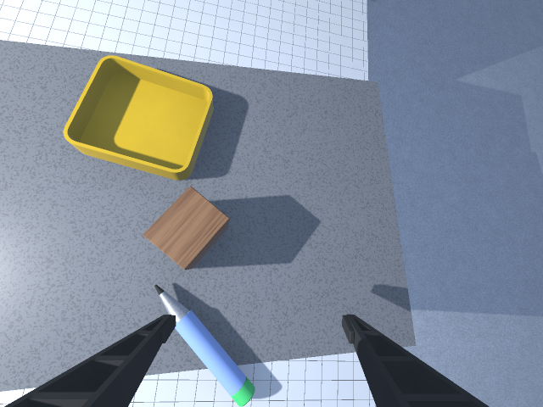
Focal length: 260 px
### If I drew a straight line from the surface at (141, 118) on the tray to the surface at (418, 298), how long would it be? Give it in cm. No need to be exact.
135cm

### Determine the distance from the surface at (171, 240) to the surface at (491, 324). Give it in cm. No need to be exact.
164cm

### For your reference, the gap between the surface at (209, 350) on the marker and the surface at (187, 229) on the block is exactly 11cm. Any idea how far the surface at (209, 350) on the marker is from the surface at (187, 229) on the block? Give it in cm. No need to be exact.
11cm

